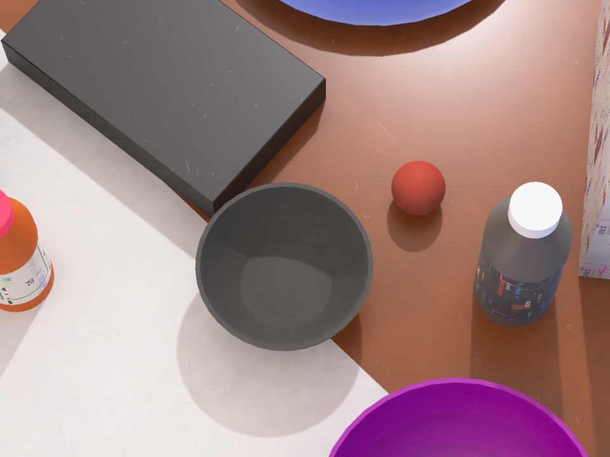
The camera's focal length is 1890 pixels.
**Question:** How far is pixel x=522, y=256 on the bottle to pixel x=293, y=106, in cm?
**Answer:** around 20.8cm

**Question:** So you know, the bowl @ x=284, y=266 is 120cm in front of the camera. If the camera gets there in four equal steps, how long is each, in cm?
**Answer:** 30cm

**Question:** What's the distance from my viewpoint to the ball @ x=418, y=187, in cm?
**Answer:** around 118.6cm

